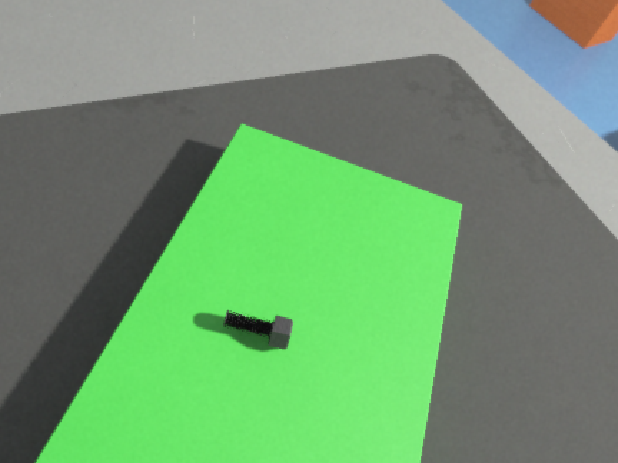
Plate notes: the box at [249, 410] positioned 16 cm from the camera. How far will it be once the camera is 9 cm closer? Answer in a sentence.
That comes to 7 cm.
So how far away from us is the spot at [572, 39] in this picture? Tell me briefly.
208.5 cm from the camera.
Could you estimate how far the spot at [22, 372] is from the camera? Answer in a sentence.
It's 17 cm away.
